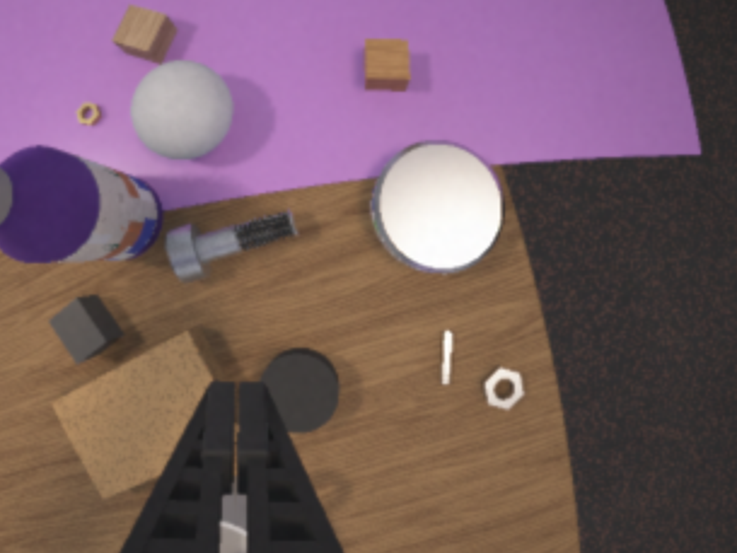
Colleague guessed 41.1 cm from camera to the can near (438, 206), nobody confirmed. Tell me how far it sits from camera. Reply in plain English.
Measured from the camera, the can near (438, 206) is 34.9 cm away.

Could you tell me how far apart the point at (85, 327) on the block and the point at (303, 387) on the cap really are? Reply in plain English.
A string stretched from the point at (85, 327) on the block to the point at (303, 387) on the cap would measure 15.4 cm.

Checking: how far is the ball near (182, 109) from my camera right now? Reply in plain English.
The z-distance from the camera to the ball near (182, 109) is 31.1 cm.

